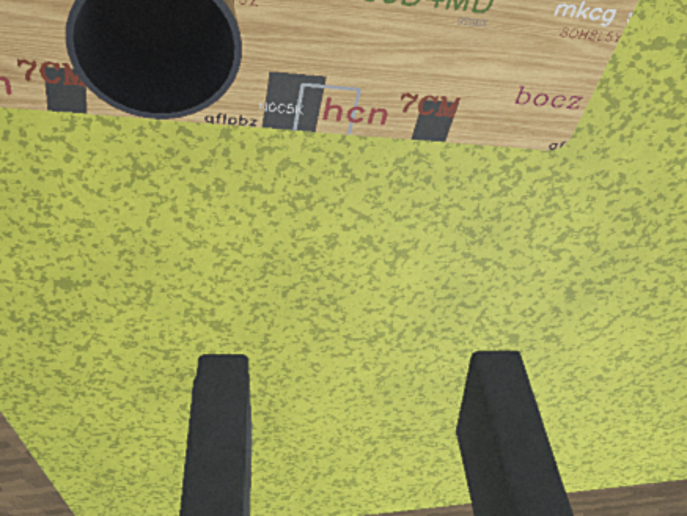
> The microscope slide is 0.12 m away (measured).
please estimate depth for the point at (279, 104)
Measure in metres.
0.454 meters
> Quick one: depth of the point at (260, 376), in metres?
0.643 meters
